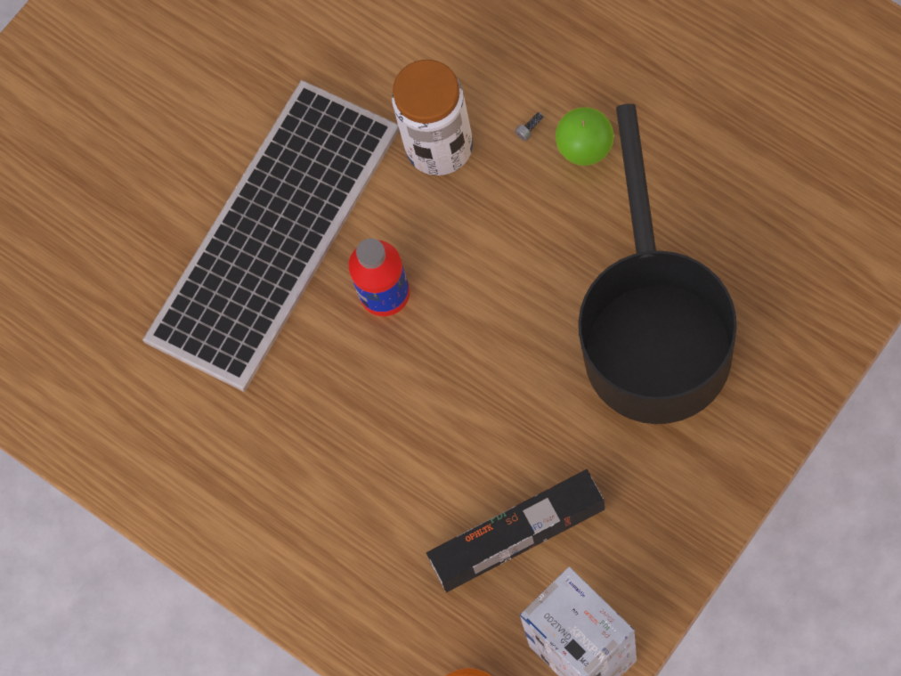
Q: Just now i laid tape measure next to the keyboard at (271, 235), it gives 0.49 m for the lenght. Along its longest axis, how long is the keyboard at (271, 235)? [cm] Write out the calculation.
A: Physical size ≈ 49.0 cm (from the question)
No estimate is needed, so the answer is 49.0 cm.
